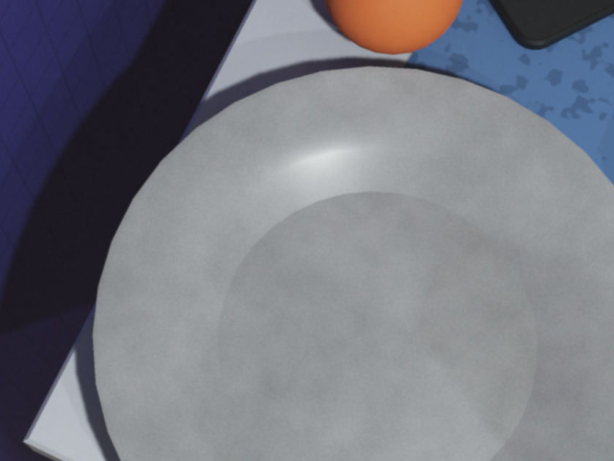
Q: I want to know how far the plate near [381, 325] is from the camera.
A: The distance between the lens and the plate near [381, 325] is 58.4 cm.
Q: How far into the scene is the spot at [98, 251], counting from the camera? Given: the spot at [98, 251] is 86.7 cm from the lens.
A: The spot at [98, 251] sits 86.7 cm from the camera.
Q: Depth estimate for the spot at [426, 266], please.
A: In camera coordinates, the spot at [426, 266] has a depth of 59.3 cm.
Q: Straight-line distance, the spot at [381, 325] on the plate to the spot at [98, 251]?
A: The 3D distance between the spot at [381, 325] on the plate and the spot at [98, 251] comes to 32.7 cm.
